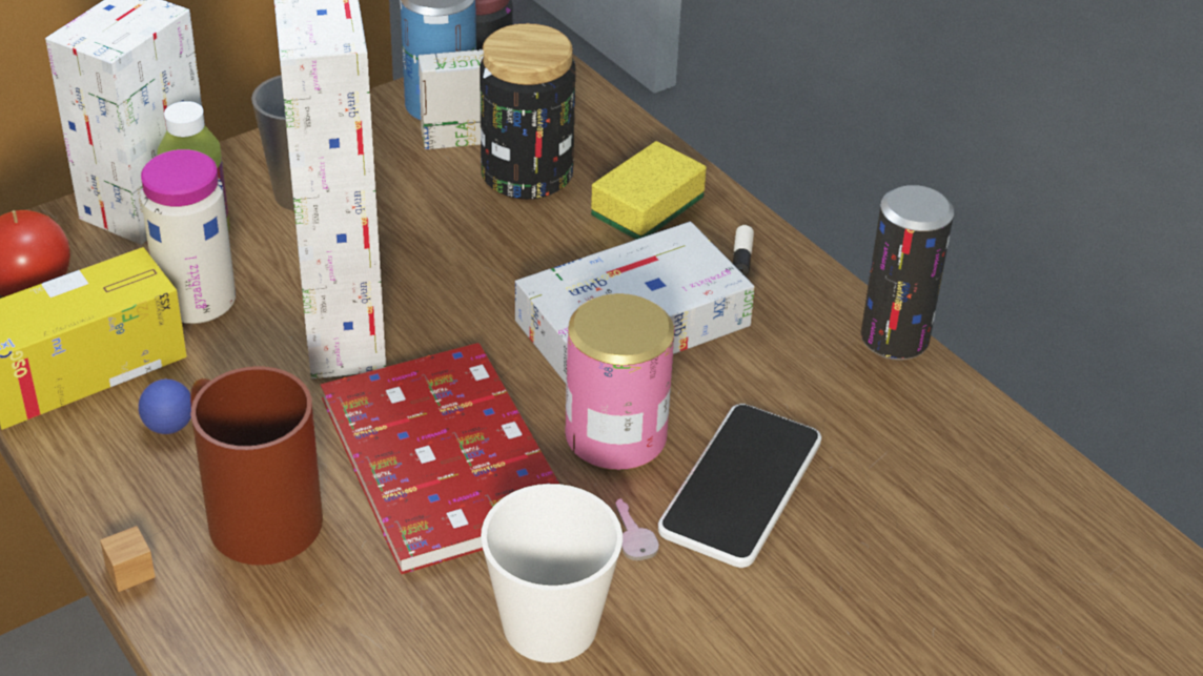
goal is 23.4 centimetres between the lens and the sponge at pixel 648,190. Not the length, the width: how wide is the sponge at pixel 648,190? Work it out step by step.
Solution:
Depth: about 151.4 cm
Edge pixels: (628, 161), (669, 221)
Apparent size = sqrt((669 - 628)^2 + (221 - 161)^2) = 73 px
Focal length: about 1800 px
Physical size = depth * apparent size / focal length = 151.4 * 73 / 1800 = 6.1 cm
